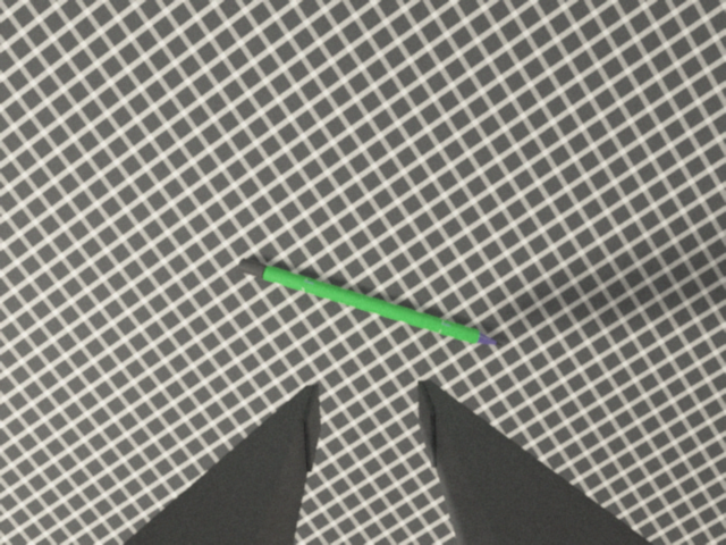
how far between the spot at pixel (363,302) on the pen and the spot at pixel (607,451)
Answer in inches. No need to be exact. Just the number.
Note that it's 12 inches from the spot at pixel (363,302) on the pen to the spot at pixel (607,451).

12

